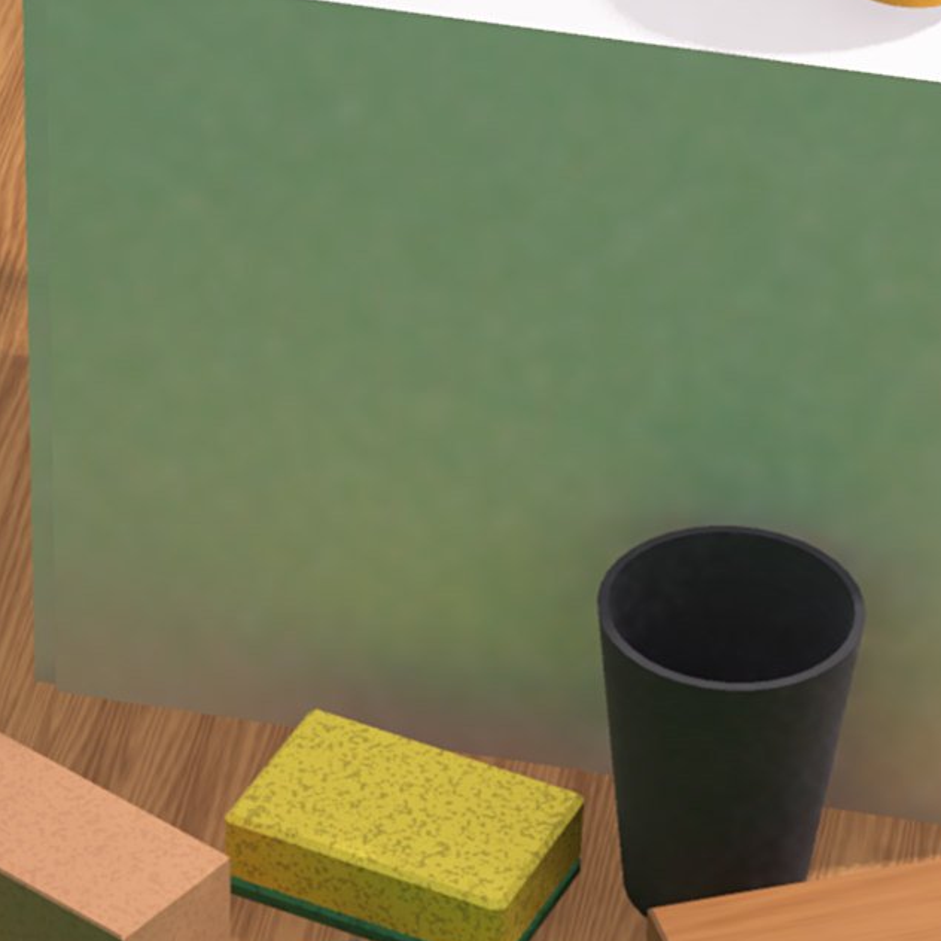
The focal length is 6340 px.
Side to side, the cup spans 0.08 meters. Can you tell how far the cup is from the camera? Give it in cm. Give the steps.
Real size = 8.0 cm (as stated)
Opposite edges: (610, 728), (844, 706)
Size in pixels = √((844 - 610)² + (728 - 706)²) = 235 px
Distance = focal length × real size / size in pixels = 6340 × 8.0 / 235 = 215.8 cm
